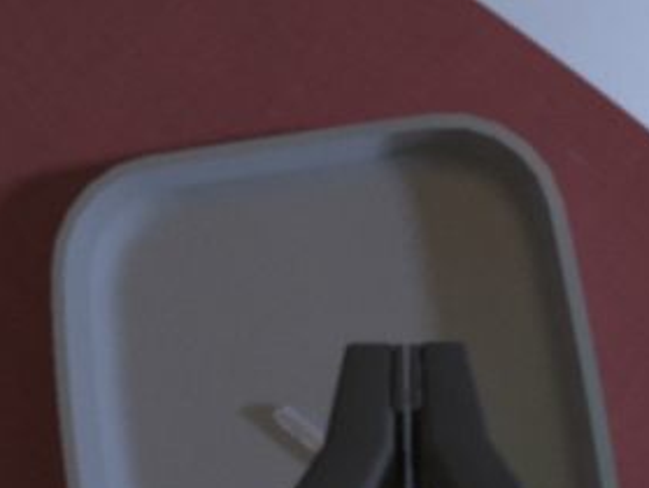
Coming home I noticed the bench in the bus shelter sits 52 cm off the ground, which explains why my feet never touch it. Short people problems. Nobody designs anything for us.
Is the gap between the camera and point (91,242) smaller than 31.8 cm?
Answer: Yes
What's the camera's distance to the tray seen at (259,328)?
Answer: Approx. 25.7 cm
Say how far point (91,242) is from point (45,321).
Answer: Approx. 4.1 cm
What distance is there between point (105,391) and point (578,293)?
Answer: Approx. 18.5 cm
